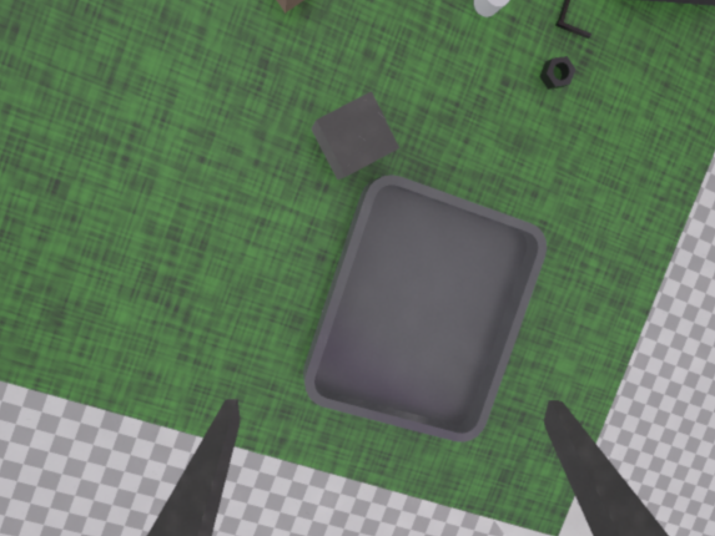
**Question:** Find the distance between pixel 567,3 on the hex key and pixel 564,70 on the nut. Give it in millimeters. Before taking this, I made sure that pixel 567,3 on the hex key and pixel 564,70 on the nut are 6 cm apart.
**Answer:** I get 60 millimeters.

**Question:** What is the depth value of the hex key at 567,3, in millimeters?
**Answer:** 462 millimeters from the camera.

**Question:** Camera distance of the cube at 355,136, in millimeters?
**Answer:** The depth is 400 millimeters.

